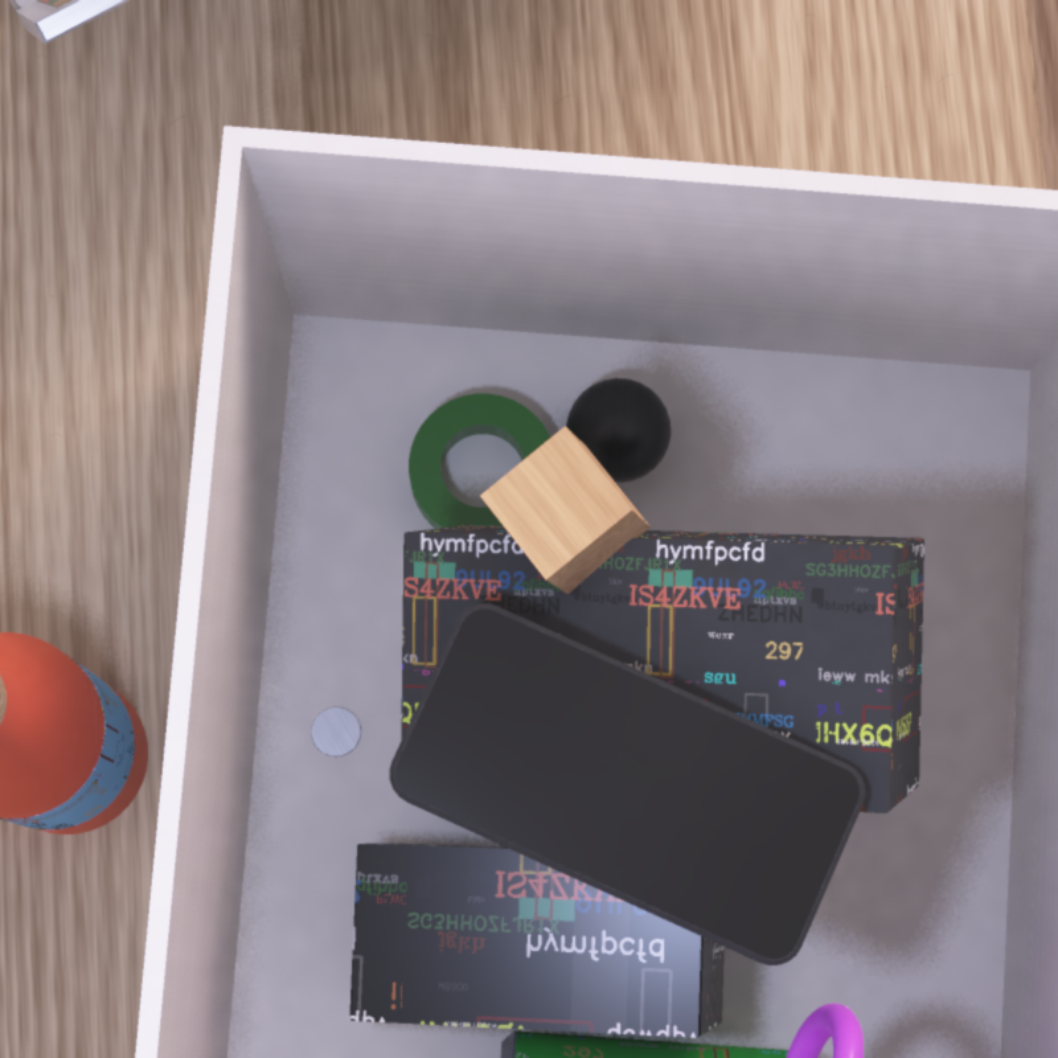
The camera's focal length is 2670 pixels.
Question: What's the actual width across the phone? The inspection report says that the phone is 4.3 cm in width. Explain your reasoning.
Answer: Actual size = 4.3 cm (your figure)
There's nothing to calculate: the width is 4.3 cm.
